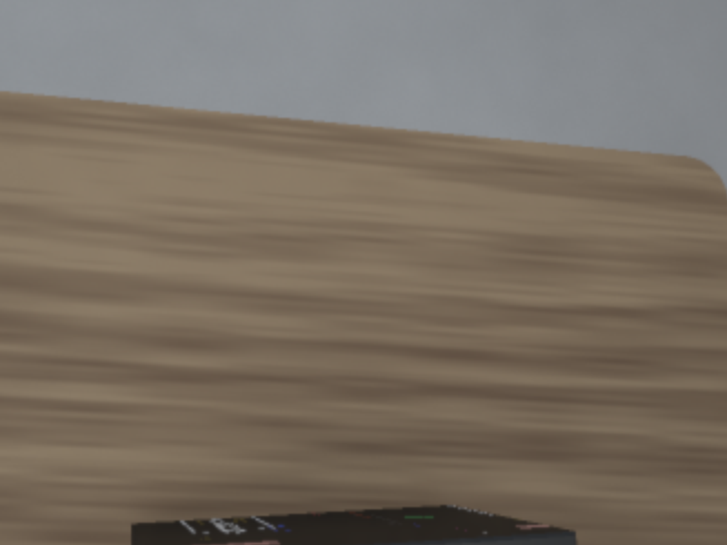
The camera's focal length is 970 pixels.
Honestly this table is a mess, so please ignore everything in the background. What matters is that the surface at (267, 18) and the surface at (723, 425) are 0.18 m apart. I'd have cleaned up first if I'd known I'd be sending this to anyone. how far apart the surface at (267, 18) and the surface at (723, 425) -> 0.18 m
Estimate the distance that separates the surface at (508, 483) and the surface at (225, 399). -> ~0.084 m
